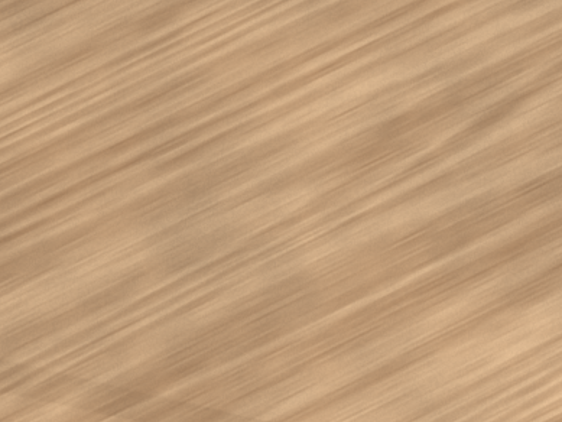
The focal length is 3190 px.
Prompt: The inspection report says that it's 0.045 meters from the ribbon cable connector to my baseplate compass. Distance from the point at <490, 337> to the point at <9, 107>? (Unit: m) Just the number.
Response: 0.197

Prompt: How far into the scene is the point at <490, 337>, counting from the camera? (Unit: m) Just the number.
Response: 1.173

